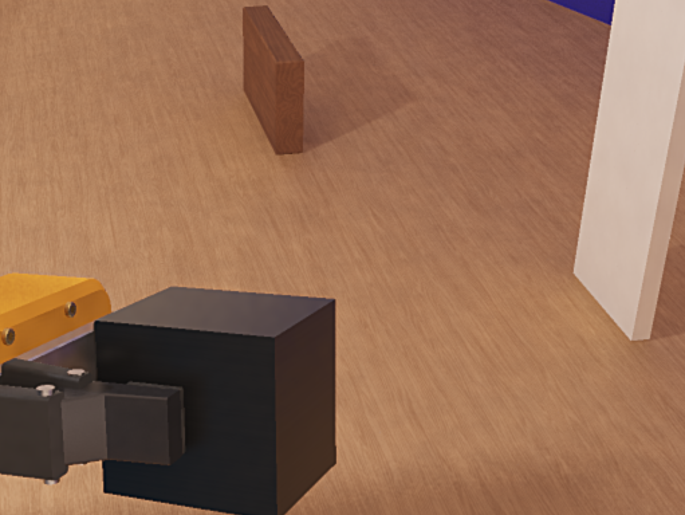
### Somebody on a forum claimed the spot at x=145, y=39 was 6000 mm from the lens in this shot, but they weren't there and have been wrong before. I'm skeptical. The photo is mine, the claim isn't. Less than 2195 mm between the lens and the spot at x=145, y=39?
No.

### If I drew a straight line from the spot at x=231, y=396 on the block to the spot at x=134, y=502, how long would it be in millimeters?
1441 mm.

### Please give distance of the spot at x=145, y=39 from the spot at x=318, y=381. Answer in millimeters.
3290 mm.

